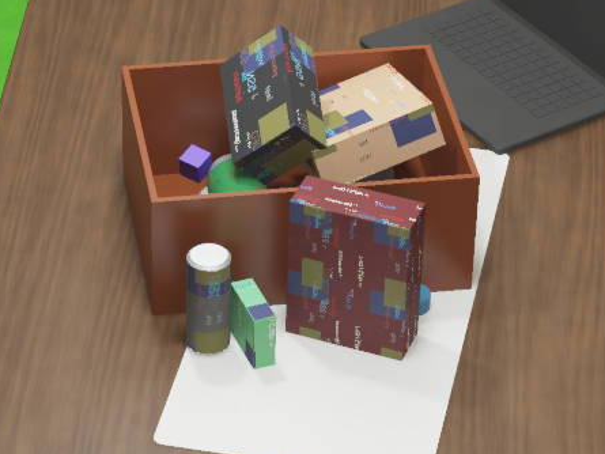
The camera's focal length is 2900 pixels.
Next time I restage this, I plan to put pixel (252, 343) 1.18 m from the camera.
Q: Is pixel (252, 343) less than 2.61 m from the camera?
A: No
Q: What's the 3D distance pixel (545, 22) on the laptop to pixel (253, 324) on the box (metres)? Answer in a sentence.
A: A string stretched from pixel (545, 22) on the laptop to pixel (253, 324) on the box would measure 0.84 m.
